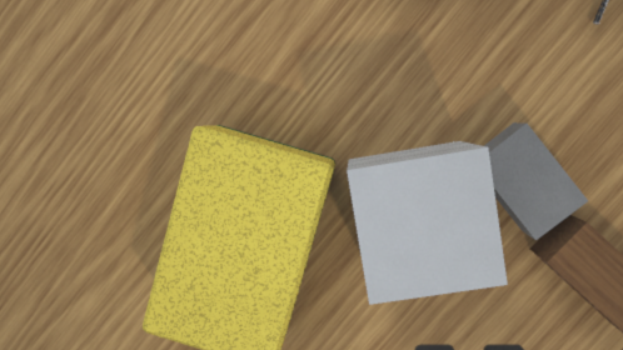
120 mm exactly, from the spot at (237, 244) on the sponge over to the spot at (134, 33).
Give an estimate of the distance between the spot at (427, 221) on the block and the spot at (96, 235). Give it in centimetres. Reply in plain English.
It comes to 17.4 cm.

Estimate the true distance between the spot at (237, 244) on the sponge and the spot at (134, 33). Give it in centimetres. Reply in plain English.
It's 12 cm.

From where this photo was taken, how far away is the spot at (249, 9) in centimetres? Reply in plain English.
It's 25.6 cm away.

